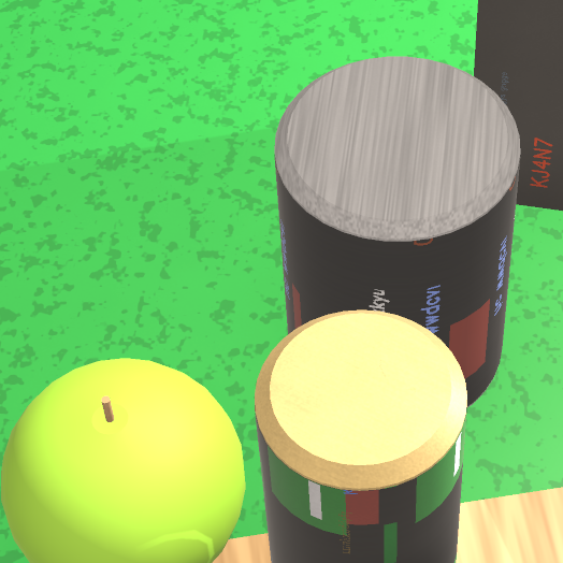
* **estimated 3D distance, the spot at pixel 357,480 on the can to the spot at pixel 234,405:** 177 mm.
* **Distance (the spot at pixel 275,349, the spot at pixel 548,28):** 182 mm.
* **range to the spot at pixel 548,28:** 550 mm.
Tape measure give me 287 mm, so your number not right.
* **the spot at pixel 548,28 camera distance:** 287 mm.
